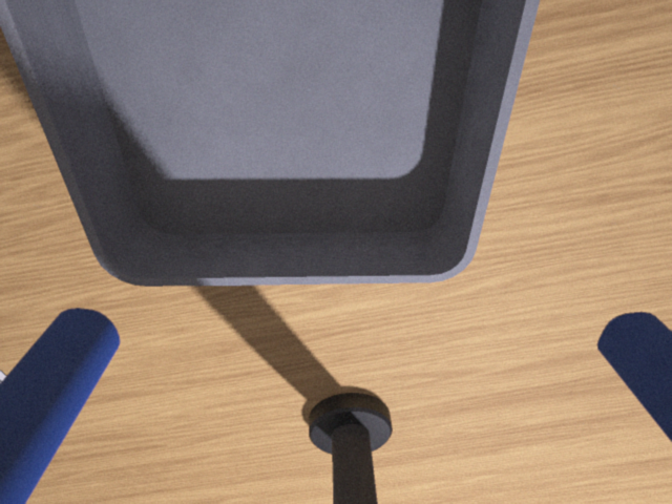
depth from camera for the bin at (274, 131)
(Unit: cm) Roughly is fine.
Approximately 25 centimeters.
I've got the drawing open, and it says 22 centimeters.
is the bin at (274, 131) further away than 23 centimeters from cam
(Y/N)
N.
